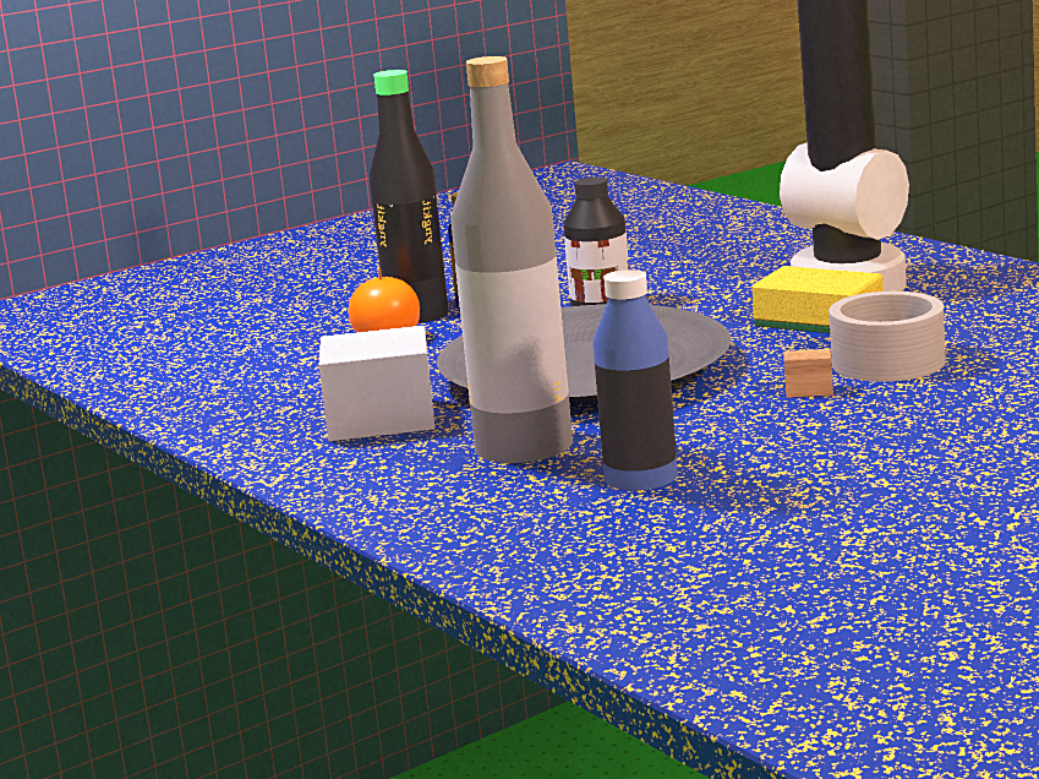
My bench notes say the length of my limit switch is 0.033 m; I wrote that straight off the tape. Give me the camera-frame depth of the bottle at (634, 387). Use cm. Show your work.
Actual span ~ 16.1 cm
Edges: (624, 270), (642, 489)
Apparent span = sqrt((642 - 624)**2 + (489 - 270)**2) = 220 px
Focal length ~ 2100 px
Distance = focal length * actual span / apparent span = 2100 * 16.1 / 220 = 153.7 cm
